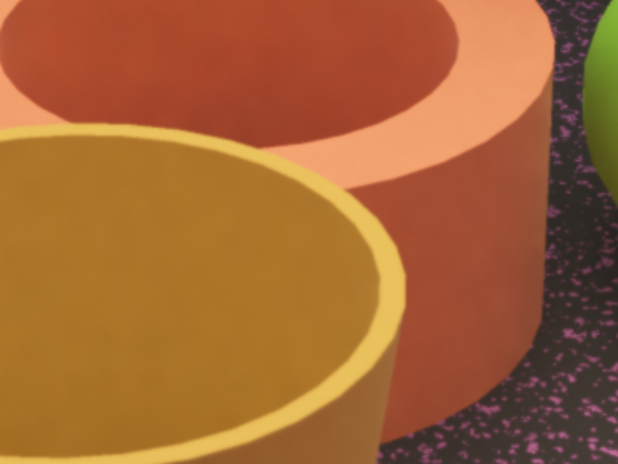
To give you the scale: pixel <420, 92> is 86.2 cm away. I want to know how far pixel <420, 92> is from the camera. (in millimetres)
862

